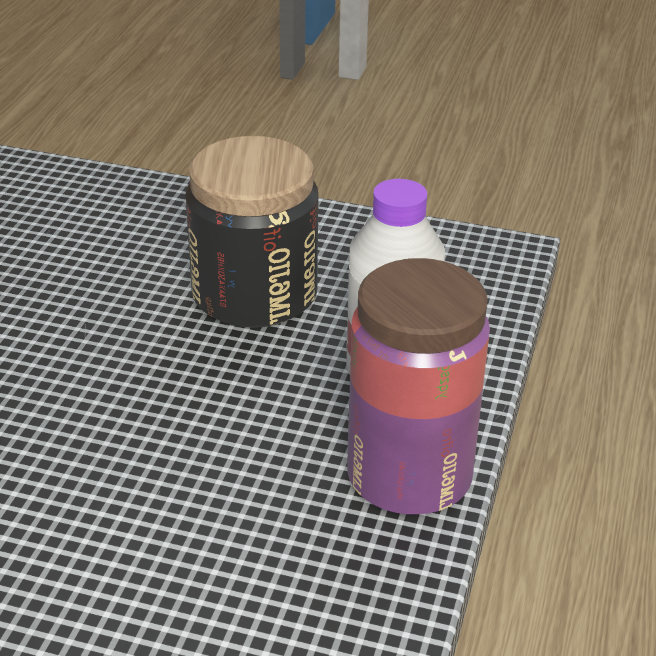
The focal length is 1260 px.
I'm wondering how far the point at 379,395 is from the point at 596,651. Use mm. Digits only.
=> 1099
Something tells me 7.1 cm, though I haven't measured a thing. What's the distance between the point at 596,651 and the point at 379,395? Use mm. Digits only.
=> 1099
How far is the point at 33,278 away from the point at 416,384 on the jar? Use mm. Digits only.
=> 341
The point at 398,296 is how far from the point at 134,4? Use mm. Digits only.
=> 2746
